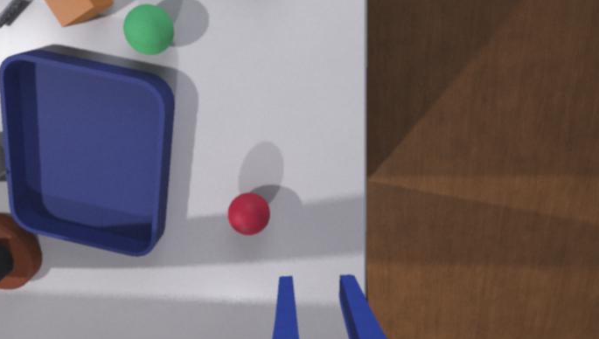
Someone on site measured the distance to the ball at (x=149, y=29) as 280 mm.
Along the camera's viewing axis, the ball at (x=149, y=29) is 280 mm out.
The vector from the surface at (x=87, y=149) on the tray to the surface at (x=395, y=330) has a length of 957 mm.
